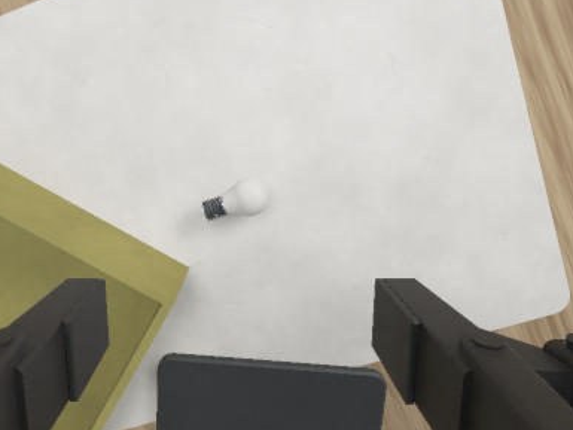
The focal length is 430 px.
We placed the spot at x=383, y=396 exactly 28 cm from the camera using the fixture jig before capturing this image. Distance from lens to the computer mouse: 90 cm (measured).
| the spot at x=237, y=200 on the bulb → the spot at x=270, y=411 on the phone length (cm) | 13.9 |
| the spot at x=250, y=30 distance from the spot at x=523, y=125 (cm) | 15.8 |
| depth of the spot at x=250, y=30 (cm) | 23.2 |
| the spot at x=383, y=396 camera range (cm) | 28 |
